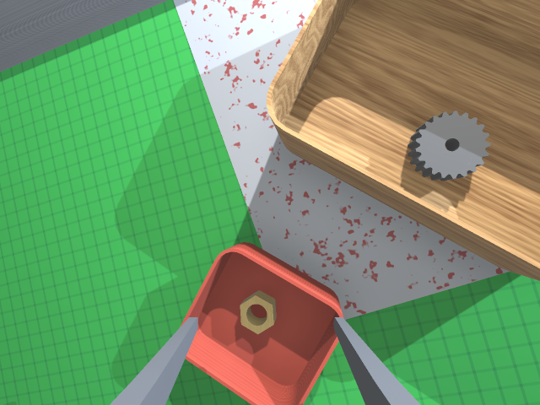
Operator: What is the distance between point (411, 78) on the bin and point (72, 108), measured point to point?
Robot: approximately 37.7 cm
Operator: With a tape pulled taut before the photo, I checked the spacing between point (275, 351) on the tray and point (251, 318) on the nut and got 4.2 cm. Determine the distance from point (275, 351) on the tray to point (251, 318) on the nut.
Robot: 4.2 cm
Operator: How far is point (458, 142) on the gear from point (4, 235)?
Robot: approximately 50.9 cm
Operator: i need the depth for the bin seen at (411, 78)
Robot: approximately 24.5 cm
